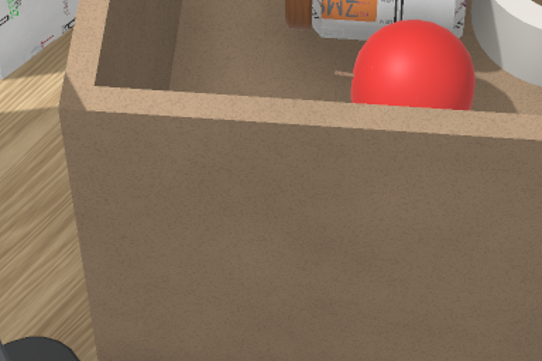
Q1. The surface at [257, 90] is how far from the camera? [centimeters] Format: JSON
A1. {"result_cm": 108.7}

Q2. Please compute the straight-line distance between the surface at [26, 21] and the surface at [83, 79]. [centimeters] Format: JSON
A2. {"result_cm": 27.5}

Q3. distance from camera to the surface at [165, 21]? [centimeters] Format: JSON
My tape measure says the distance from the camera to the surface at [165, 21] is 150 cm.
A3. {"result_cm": 150}

